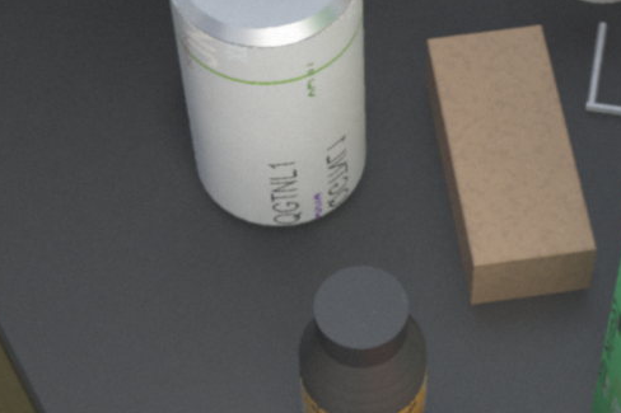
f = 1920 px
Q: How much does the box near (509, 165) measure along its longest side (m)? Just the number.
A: 0.107
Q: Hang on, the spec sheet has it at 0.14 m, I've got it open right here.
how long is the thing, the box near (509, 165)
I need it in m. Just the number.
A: 0.14
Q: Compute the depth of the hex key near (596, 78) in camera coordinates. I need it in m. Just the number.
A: 1.005
